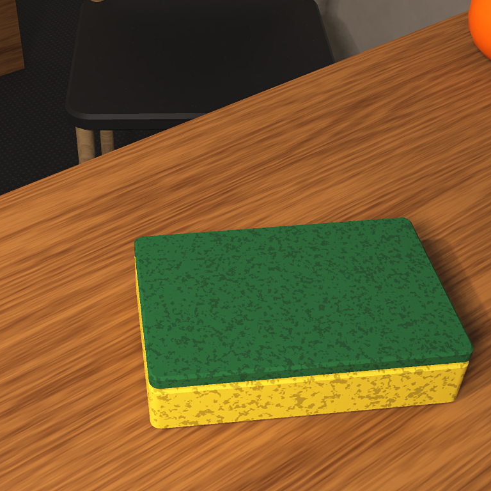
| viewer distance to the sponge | 28.8 centimetres |
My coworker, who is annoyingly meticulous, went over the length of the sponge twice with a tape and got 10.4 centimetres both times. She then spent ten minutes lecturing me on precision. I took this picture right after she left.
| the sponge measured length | 10.4 centimetres |
